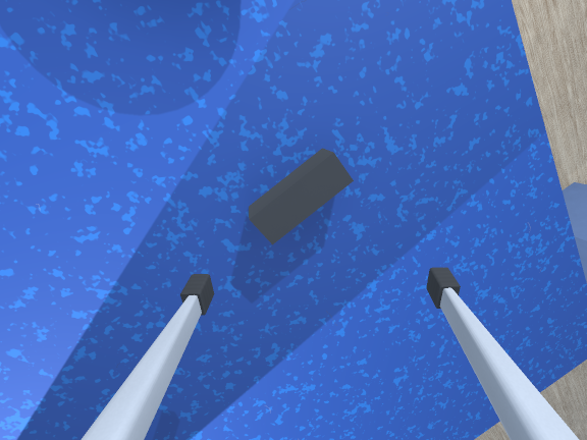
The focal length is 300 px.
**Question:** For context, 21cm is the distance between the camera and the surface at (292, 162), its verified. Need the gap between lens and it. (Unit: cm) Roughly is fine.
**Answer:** 21cm.

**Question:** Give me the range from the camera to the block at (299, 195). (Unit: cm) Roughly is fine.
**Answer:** 19cm.

